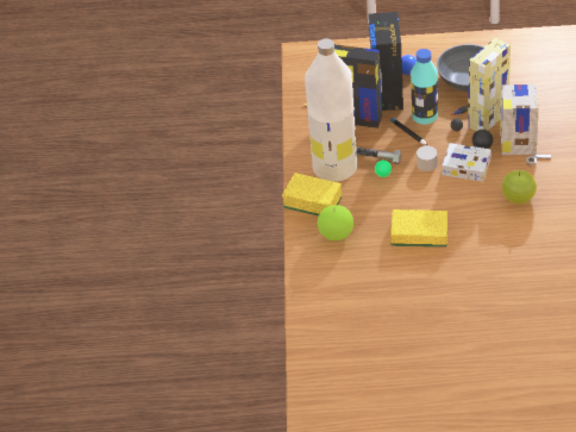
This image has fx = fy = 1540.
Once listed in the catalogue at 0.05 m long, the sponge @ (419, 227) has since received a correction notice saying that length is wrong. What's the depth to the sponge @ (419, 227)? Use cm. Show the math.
Physical size ≈ 10.2 cm
Endpoints: (392, 227), (446, 229)
Apparent size = sqrt((446 - 392)^2 + (229 - 227)^2) = 54 px
Distance from the camera = focal length * physical size / apparent size = 1540 * 10.2 / 54 = 290.9 cm
